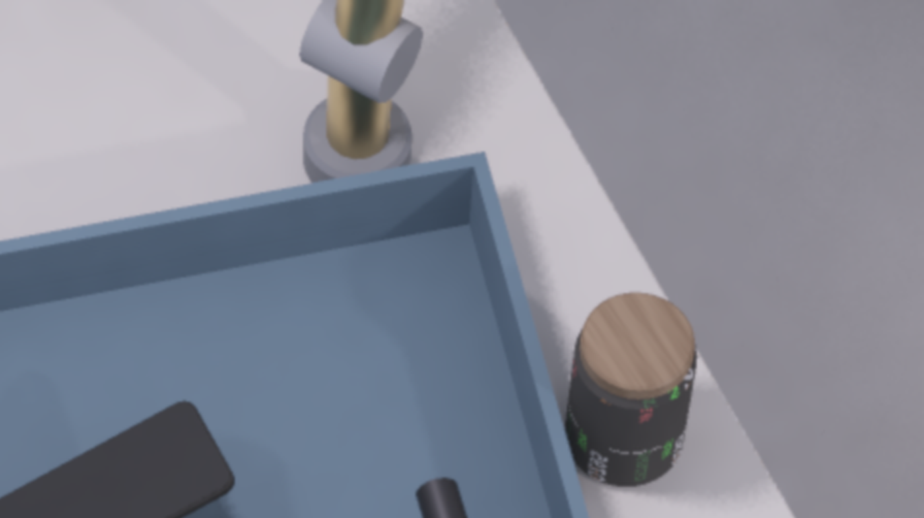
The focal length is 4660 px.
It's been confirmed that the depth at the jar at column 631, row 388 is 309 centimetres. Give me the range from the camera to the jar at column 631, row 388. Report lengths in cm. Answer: 309 centimetres
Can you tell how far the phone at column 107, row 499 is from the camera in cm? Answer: 314 centimetres
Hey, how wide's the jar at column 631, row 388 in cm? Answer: 8 centimetres
